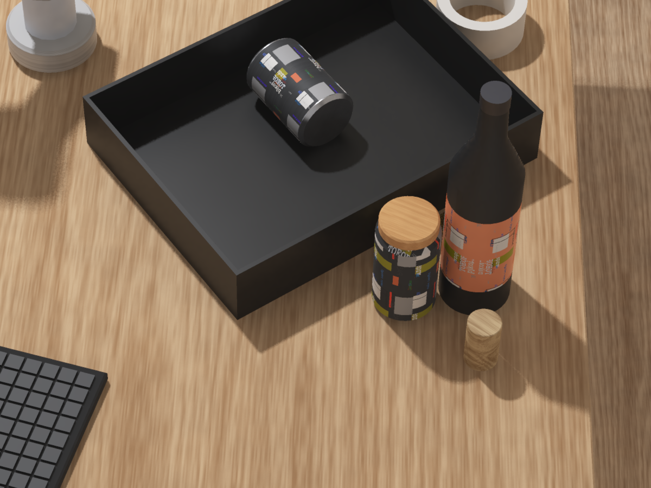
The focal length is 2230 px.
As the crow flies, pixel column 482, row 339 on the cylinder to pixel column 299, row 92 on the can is 0.4 m.
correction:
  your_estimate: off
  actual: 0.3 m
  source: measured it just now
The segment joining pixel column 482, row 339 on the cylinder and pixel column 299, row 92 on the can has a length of 0.3 m.
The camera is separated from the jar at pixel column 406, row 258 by 1.8 m.
